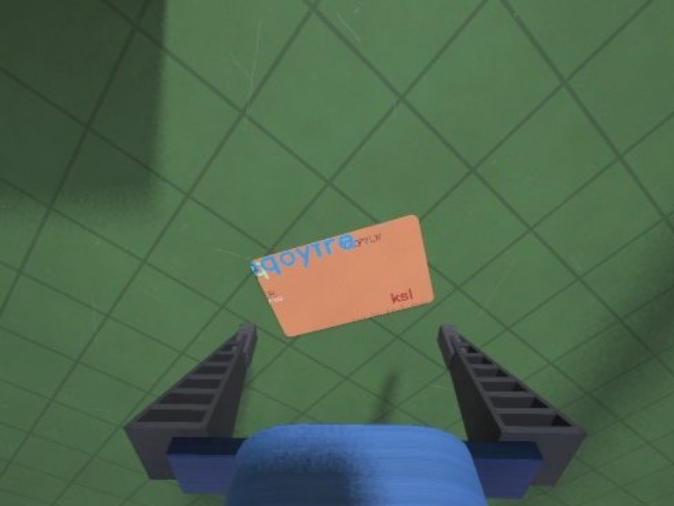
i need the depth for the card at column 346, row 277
approximately 18cm

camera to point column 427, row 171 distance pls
approximately 15cm

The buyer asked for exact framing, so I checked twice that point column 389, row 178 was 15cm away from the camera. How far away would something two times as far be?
30cm

